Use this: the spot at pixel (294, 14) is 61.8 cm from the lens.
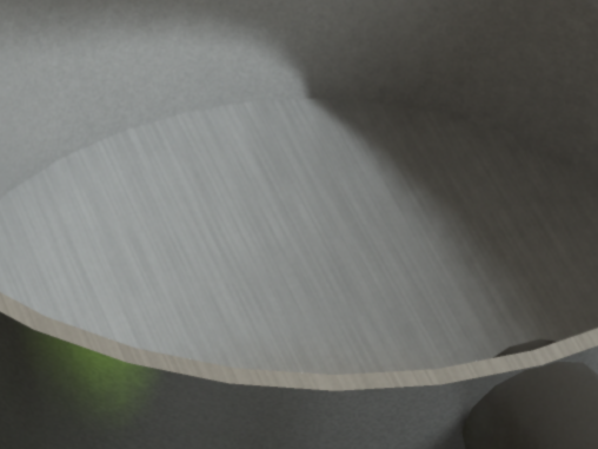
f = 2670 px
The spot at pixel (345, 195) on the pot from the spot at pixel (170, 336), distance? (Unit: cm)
5.9

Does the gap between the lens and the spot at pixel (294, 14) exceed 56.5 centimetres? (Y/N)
Y

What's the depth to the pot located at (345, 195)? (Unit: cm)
61.2

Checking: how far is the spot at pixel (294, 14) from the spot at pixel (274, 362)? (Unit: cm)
8.9

